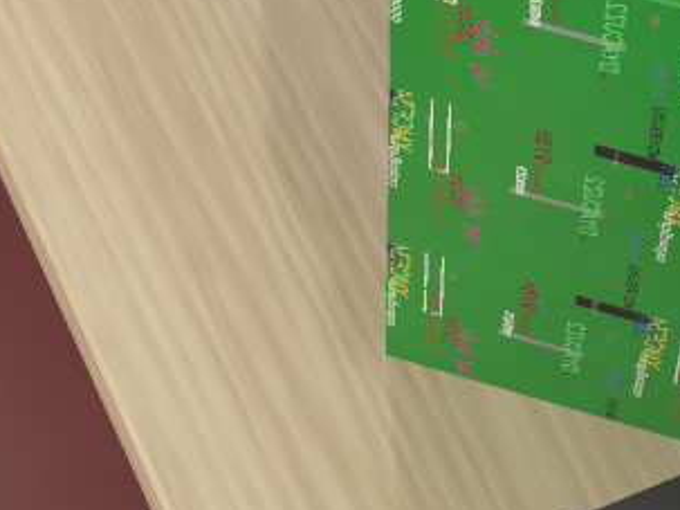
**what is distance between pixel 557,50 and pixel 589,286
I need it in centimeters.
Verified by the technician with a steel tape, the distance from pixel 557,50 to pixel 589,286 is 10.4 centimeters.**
10.4

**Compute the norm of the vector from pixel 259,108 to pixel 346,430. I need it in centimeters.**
11.7

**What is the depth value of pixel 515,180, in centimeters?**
72.2

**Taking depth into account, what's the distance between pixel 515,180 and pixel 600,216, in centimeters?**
2.4

